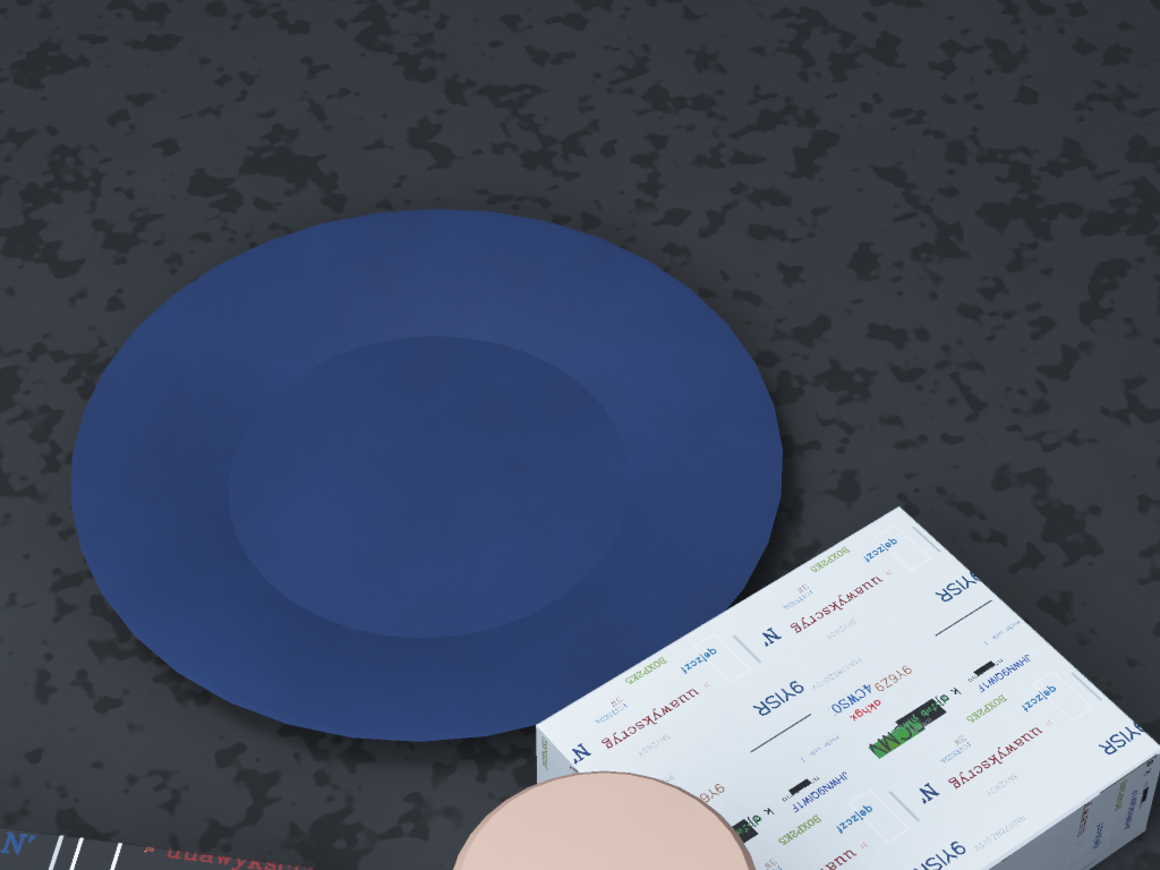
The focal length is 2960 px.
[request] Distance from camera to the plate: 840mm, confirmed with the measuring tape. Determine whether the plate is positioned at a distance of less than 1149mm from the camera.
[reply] Yep
